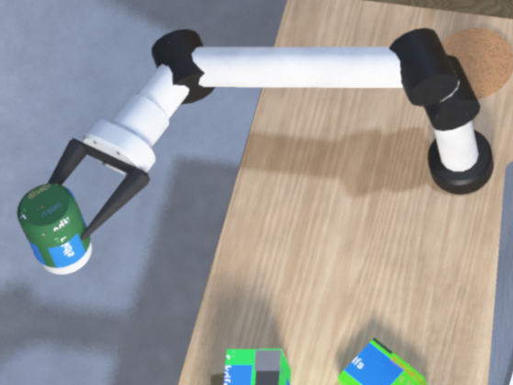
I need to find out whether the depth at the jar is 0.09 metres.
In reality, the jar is 0.06 metres wide.
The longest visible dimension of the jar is 0.11 metres.
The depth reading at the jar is 2.41 metres.
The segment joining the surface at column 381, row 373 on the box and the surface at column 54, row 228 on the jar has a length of 0.43 metres.
